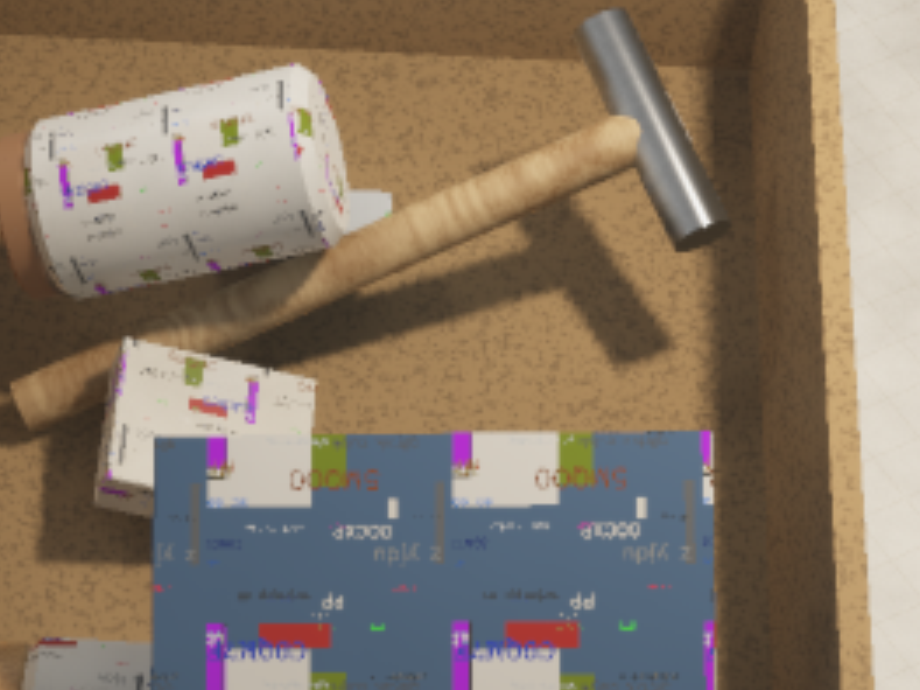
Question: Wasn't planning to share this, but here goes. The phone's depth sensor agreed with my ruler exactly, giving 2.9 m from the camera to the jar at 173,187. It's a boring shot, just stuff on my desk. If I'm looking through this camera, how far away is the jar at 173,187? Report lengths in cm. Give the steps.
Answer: Distance ≈ 290.0 cm (your figure)
Answer: 290.0 cm
